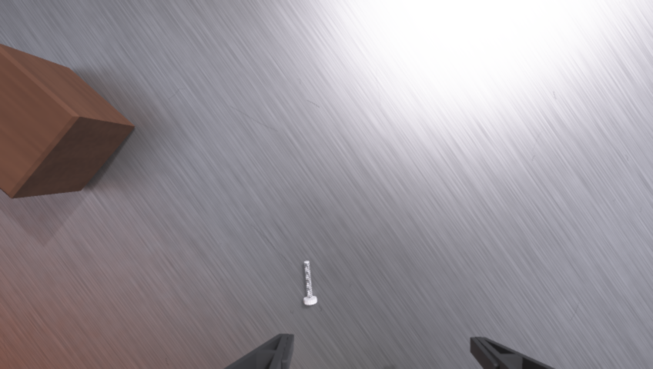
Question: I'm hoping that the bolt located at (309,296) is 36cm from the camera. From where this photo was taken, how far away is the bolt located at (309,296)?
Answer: 20.6cm

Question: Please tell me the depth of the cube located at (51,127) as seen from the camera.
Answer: 16.1cm

